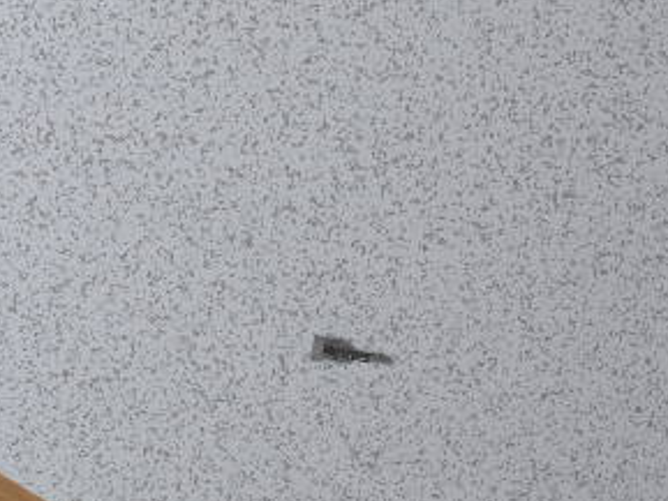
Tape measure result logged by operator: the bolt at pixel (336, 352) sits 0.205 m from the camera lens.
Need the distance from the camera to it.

0.205 m

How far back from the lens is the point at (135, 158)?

roughly 0.201 m

